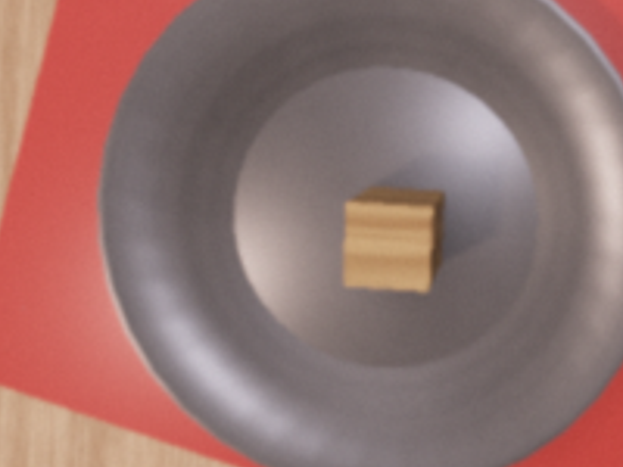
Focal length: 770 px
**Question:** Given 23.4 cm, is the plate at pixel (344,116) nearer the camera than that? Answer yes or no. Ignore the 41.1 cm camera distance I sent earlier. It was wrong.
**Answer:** No

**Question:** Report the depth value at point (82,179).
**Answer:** 36.4 cm

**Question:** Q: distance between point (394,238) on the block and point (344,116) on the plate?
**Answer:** 6.8 cm

